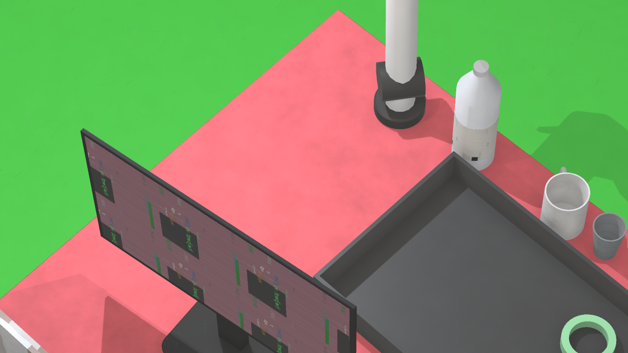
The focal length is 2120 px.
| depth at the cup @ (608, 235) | 4.19 meters. |
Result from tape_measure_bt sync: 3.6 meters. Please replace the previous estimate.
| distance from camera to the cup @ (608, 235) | 3.6 meters. |
